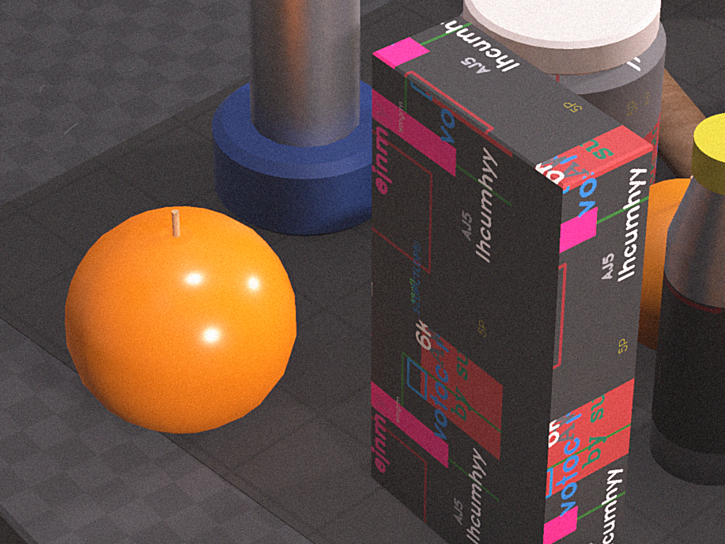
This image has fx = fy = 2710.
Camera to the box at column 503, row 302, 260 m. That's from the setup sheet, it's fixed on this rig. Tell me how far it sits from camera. I think there's been a mix-up: it looks like 0.844 m, not 260 m.
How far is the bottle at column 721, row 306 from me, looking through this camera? 0.908 m
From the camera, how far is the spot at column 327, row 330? 1.026 m
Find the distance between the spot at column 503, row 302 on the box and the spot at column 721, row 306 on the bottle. 0.1 m
